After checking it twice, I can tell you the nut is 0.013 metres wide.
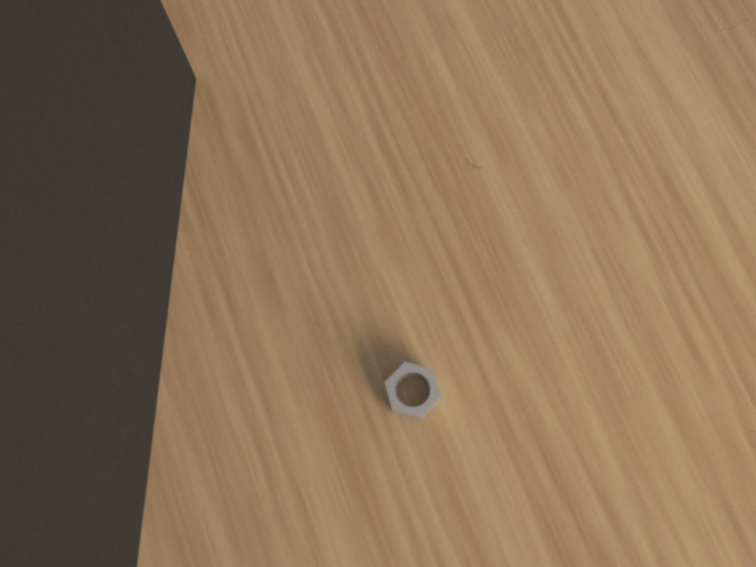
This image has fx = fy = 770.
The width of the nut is 0.013 metres.
